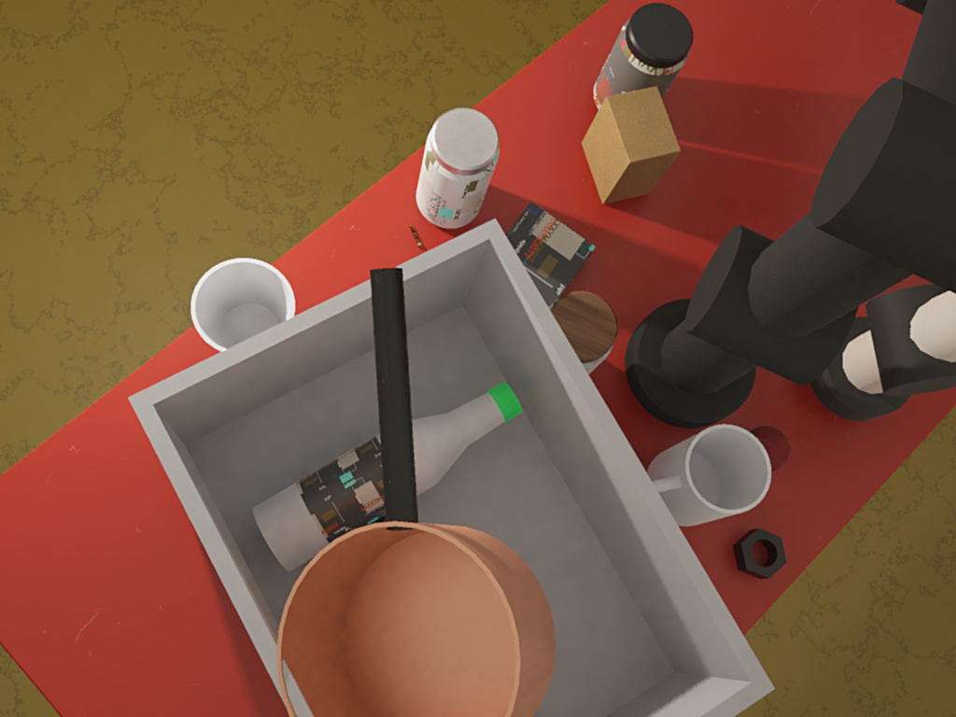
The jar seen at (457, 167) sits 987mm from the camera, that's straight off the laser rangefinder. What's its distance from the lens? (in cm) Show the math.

Depth ≈ 98.7 cm (as stated)
Answer: 98.7 cm
